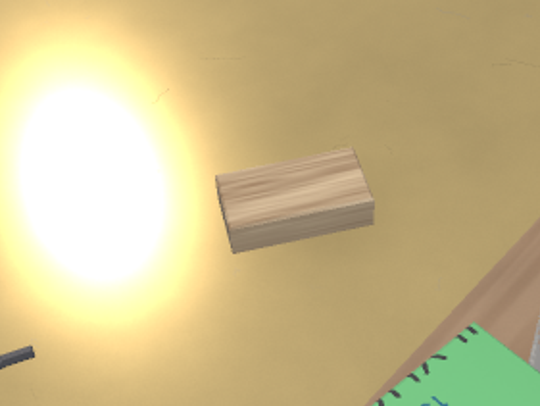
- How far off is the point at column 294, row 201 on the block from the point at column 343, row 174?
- 2 centimeters
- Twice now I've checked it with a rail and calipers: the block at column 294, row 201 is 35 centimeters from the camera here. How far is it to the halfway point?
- 17.5 centimeters
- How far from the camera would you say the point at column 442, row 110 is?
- 39.5 centimeters
